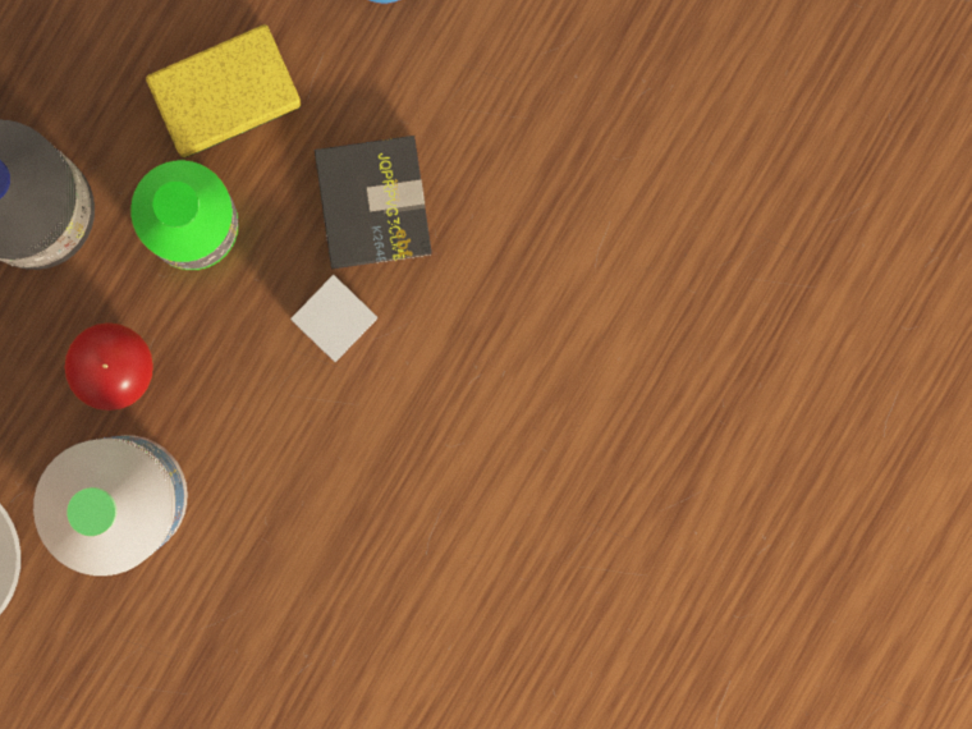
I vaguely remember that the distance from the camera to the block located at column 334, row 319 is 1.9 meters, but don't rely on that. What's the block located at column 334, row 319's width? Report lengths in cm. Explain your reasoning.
Distance from the camera ≈ 209.4 cm
Opposite edges: (312, 298), (356, 339)
Apparent size = √((356 - 312)² + (339 - 298)²) = 60 px
Focal length ≈ 2930 px
Physical size = distance from the camera × apparent size / focal length = 209.4 × 60 / 2930 = 4.3 cm
